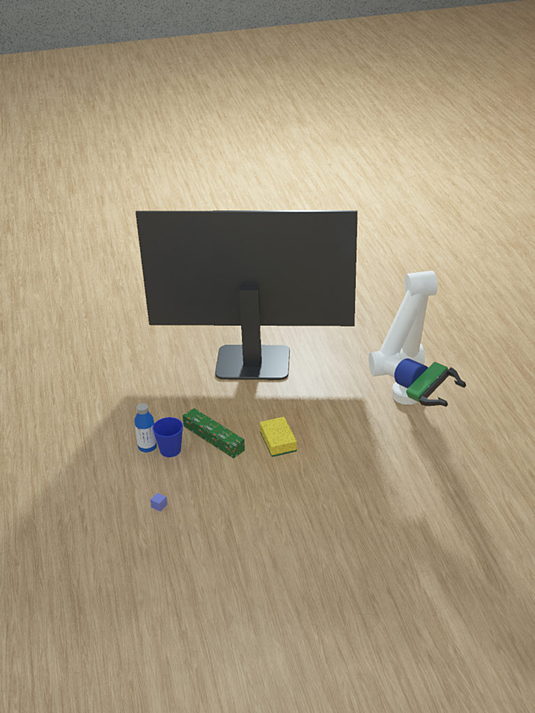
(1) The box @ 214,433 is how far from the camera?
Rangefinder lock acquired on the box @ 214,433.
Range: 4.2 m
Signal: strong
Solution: 4.2 m
